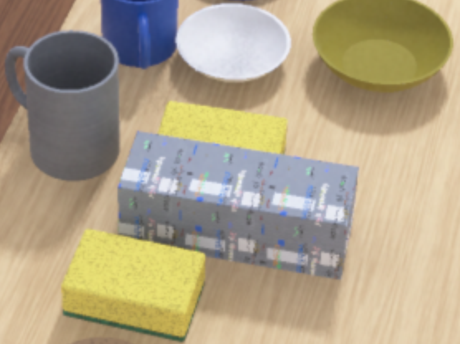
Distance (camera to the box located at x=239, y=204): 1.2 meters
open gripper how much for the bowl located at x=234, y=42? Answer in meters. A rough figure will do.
0.1 meters

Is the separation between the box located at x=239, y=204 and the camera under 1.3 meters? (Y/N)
Y

